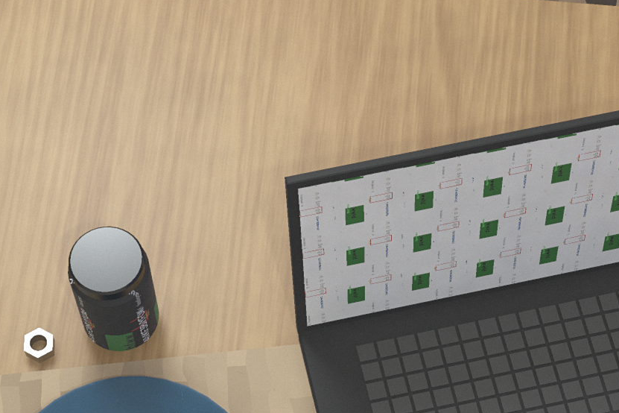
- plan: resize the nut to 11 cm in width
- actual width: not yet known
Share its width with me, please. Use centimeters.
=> 3 centimetres
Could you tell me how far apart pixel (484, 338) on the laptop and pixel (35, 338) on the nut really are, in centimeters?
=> 41 centimetres
